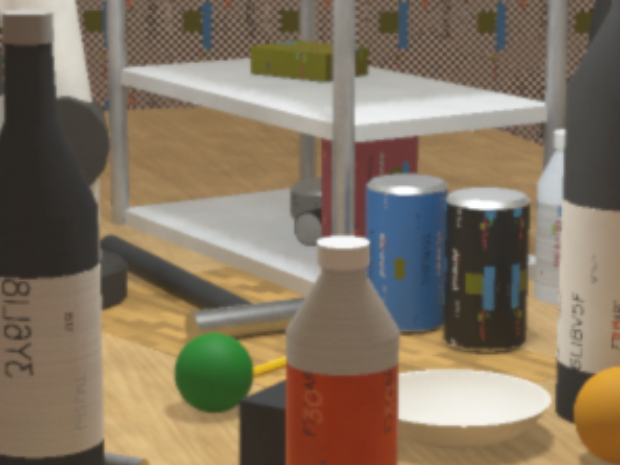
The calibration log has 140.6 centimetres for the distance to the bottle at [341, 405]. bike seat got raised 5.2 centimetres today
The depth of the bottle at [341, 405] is 140.6 centimetres.
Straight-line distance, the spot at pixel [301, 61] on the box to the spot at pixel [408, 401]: 75.1 centimetres.
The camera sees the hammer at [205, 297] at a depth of 205.2 centimetres.
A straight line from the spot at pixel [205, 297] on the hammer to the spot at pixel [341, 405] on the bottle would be 66.2 centimetres long.
